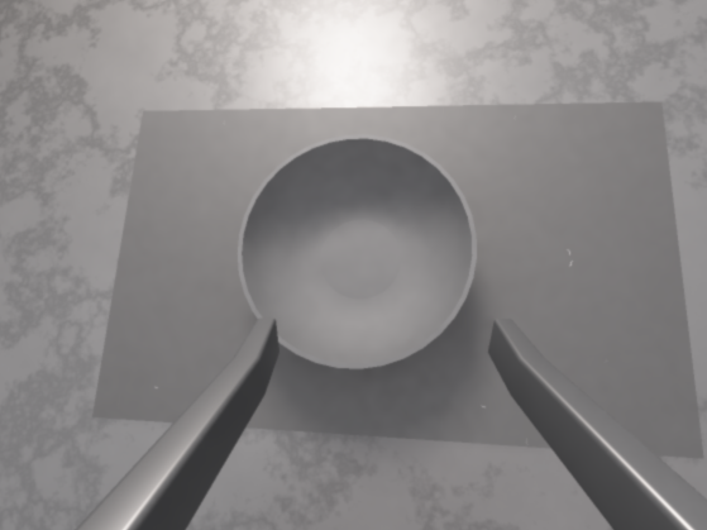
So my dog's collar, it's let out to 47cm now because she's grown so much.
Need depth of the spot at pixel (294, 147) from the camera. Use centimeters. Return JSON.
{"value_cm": 30.3}

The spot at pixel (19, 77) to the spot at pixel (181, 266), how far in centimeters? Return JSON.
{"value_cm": 26.5}

